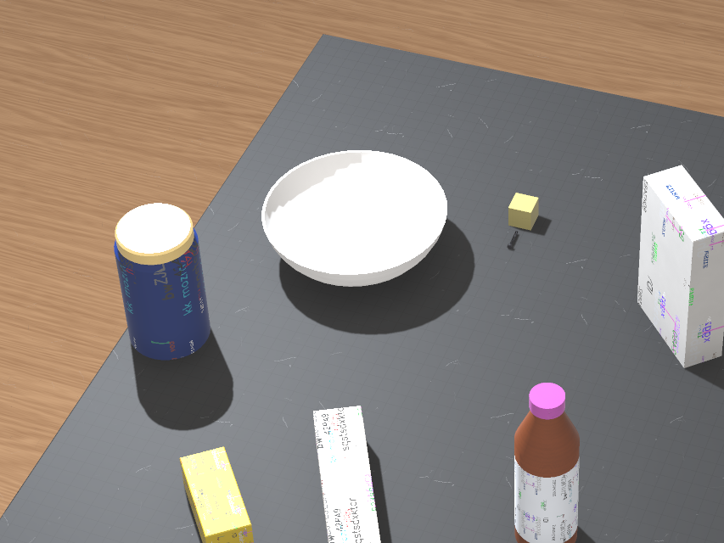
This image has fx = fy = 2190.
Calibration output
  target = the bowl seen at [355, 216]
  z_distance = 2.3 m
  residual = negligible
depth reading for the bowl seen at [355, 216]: 2.3 m
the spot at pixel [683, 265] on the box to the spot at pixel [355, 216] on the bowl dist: 0.4 m
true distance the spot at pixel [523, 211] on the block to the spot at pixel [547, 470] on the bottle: 0.45 m
